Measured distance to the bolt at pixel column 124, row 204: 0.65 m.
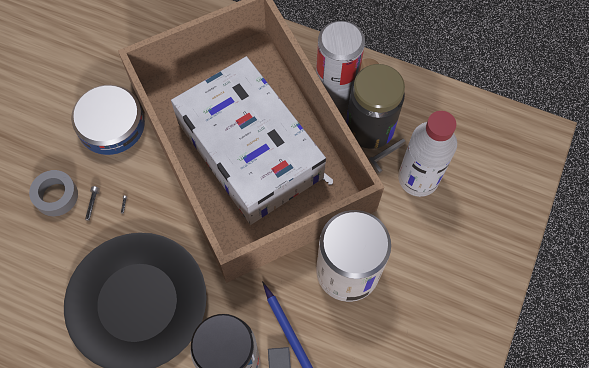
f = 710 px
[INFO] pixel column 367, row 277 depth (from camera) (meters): 0.55
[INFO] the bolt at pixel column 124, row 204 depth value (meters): 0.65
